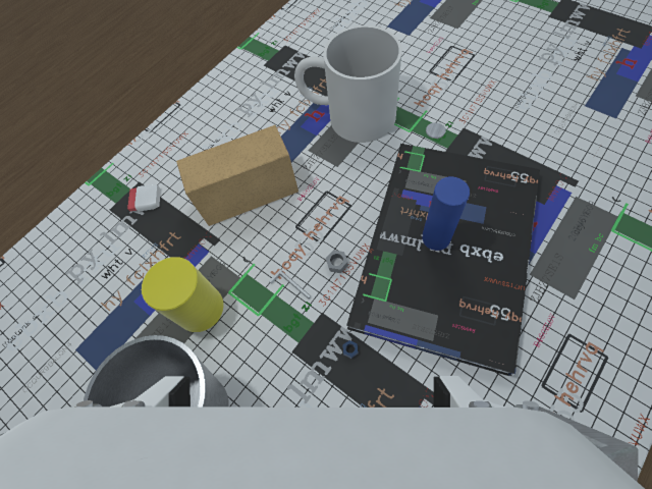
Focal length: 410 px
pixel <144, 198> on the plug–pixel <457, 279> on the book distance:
0.341 meters
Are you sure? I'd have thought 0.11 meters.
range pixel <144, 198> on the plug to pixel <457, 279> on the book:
0.341 meters
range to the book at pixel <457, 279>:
0.378 meters
